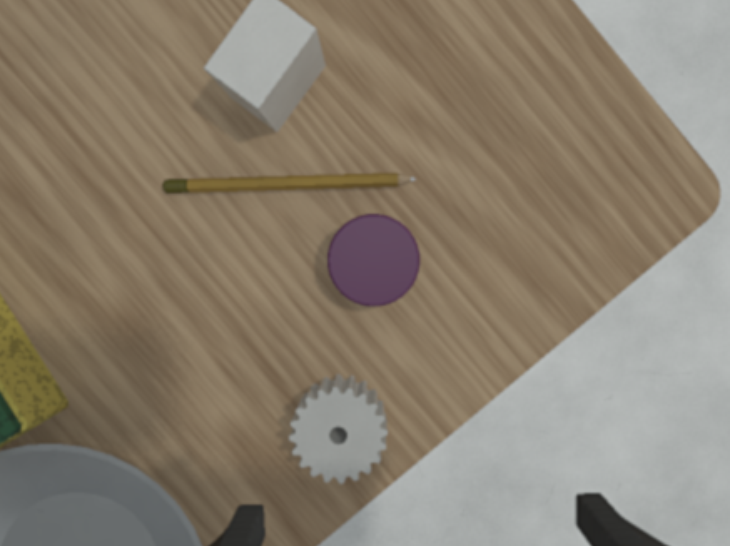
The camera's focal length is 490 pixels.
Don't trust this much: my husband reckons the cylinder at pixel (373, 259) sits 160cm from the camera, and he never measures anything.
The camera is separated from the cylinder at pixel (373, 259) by 22.3cm.
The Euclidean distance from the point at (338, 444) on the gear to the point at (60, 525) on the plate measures 15.1cm.
